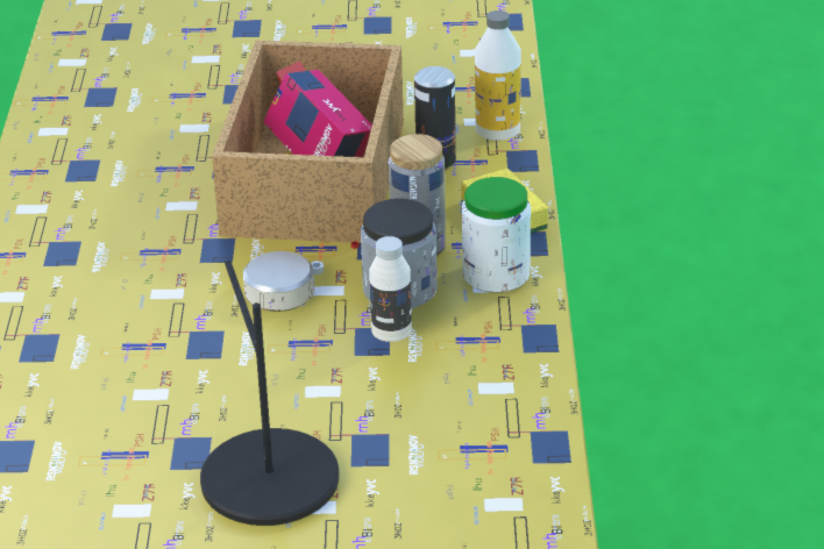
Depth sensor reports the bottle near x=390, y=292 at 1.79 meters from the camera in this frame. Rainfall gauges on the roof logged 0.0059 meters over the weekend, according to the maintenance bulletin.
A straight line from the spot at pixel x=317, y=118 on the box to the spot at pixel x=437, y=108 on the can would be 0.12 meters long.
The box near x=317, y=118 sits 1.98 meters from the camera.
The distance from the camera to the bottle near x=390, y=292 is 1.79 meters.
